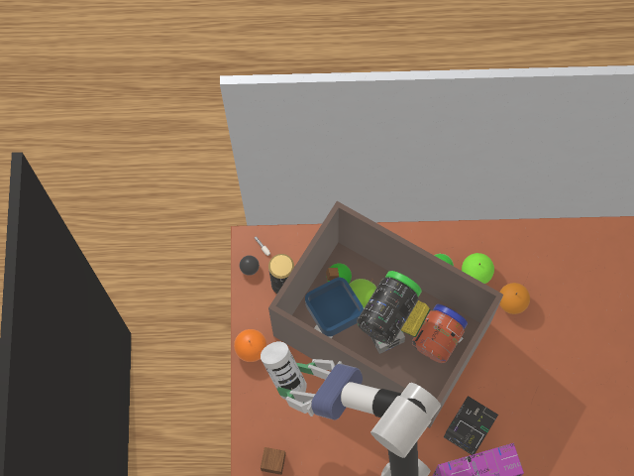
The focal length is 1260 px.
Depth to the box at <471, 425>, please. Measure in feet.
around 8.2 ft
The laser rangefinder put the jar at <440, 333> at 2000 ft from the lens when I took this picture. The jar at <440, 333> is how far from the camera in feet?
Roughly 8.4 ft. The 2000 ft figure must have the wrong number or unit.
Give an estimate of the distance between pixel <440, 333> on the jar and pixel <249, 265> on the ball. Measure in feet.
around 1.4 ft
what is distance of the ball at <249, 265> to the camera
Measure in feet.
around 8.8 ft
